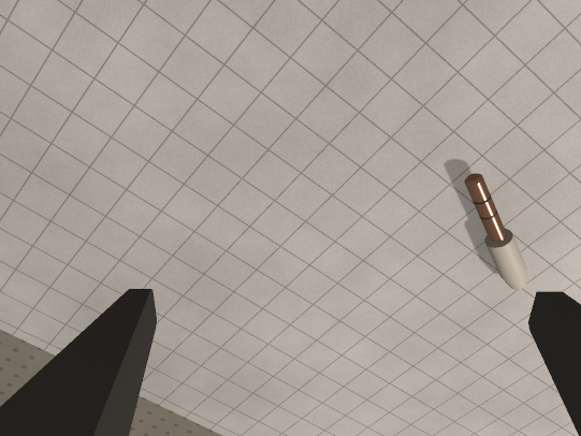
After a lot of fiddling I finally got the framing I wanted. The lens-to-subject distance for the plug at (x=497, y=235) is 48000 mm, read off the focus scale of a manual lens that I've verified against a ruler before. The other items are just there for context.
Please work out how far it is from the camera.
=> 48000 mm can't be right. It looks like about 213 mm.
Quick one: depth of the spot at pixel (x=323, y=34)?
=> About 178 mm
